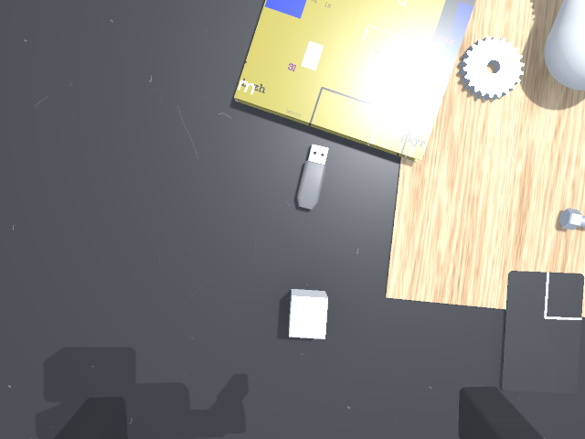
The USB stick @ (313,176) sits 31cm from the camera.
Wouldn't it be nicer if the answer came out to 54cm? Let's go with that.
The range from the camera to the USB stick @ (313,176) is 31cm.
